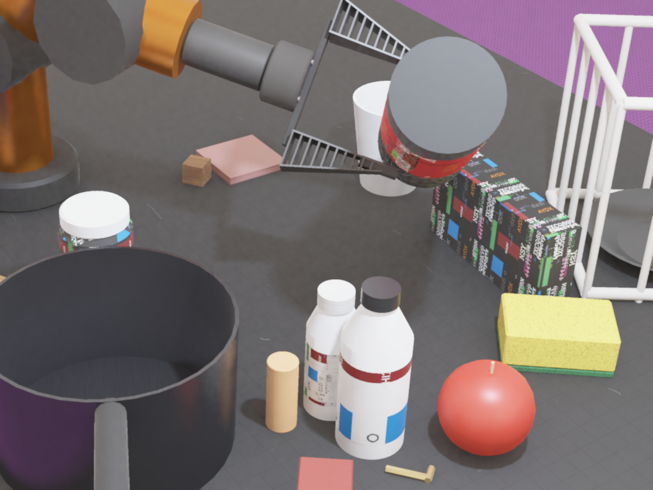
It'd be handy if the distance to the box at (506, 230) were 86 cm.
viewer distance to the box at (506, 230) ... 114 cm
